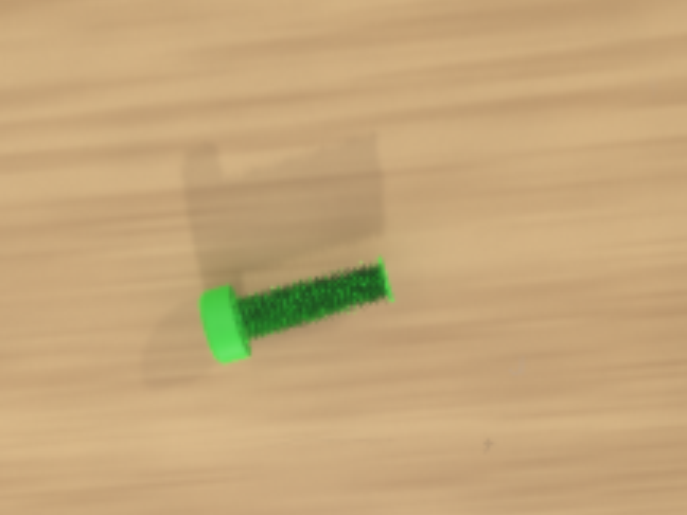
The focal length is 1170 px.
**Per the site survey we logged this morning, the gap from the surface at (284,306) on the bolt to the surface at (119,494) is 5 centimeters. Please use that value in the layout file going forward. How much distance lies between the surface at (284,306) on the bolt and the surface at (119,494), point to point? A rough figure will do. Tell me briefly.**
Straight line: 5 centimeters.

